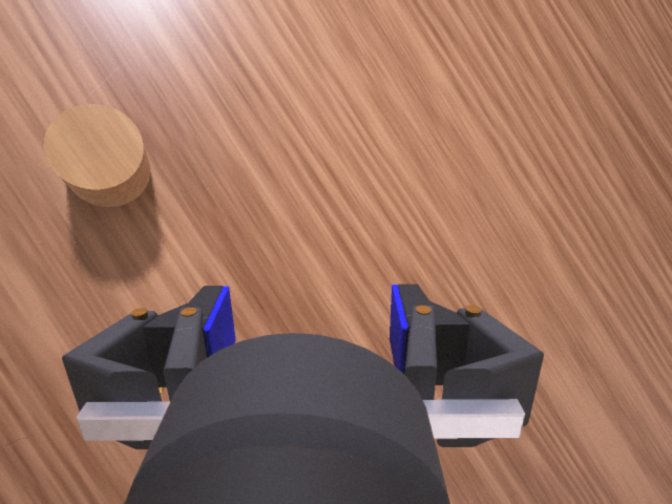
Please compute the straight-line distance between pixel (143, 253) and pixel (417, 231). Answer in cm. 17.9 centimeters
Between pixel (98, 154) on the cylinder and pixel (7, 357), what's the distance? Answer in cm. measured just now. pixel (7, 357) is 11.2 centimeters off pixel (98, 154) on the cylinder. 11.2 centimeters
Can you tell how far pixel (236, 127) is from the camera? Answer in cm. 27.6 centimeters
